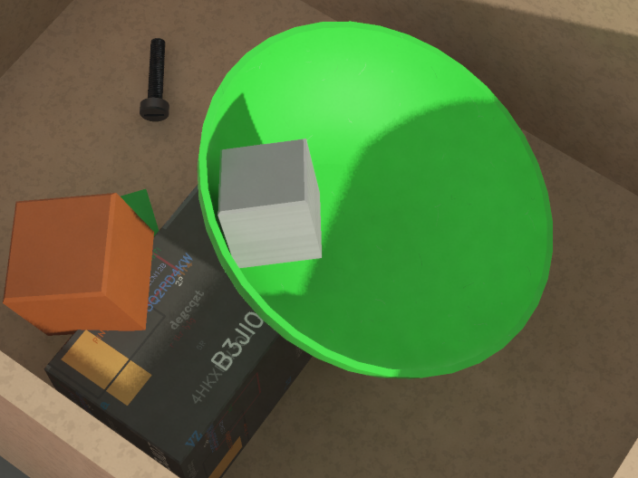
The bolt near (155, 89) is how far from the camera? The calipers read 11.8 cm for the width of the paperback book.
73 cm from the camera.
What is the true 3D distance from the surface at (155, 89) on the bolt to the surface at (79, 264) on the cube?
About 18.2 cm, straight-line.
